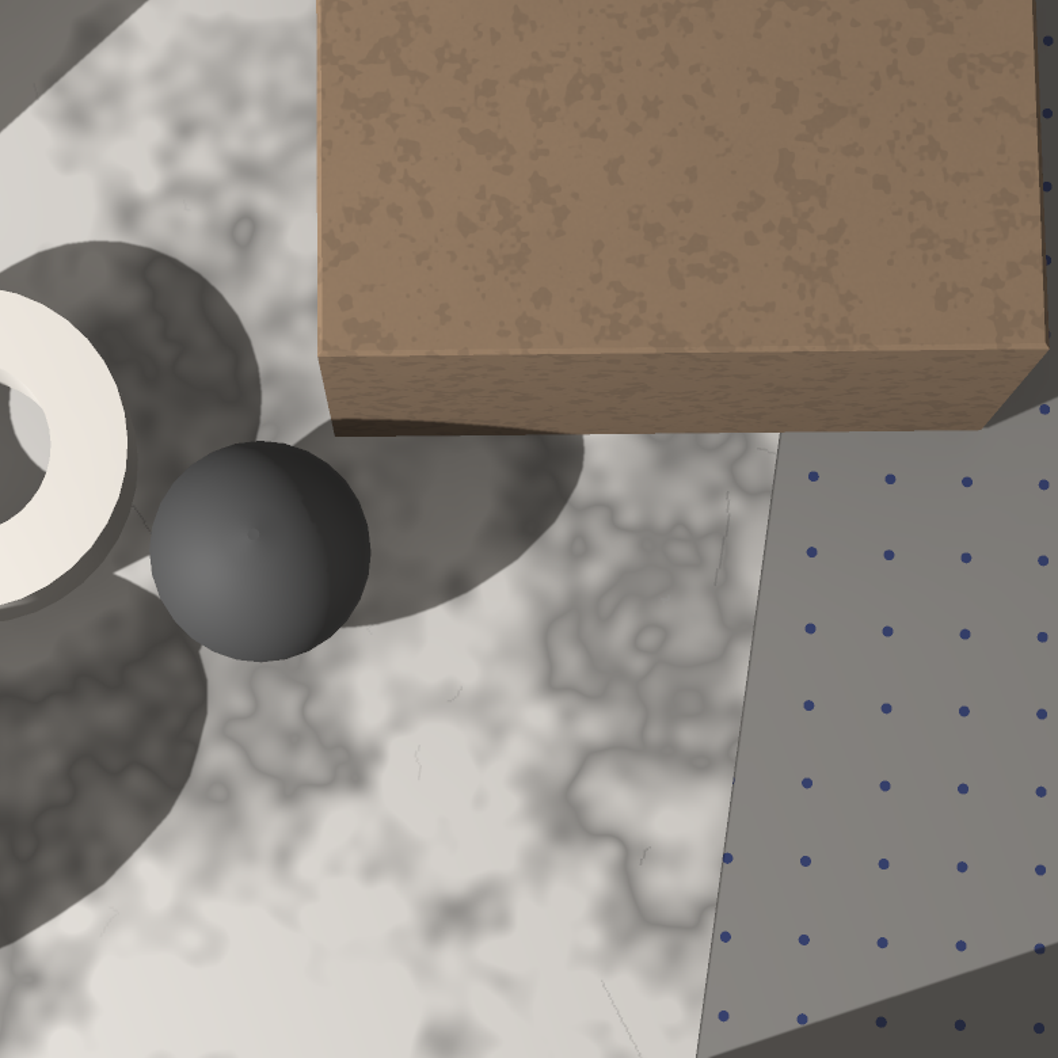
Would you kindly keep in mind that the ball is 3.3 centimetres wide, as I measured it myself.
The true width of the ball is 3.3 centimetres.
